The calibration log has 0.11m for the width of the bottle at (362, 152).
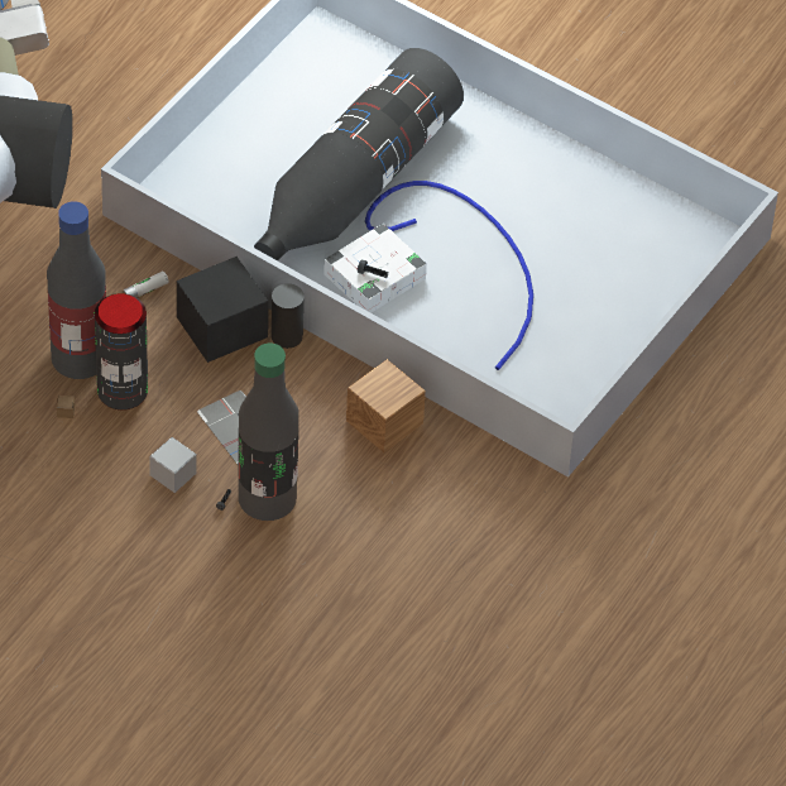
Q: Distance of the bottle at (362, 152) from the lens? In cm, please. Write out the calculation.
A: True size = 11.0 cm (as stated)
Edge pixels: (325, 132), (383, 186)
Size in pixels = √((383 − 325)² + (186 − 132)²) = 79 px
Focal length ≈ 3820 px
Depth = focal length × true size ÷ size in pixels = 3820 × 11.0 ÷ 79 = 531.9 cm
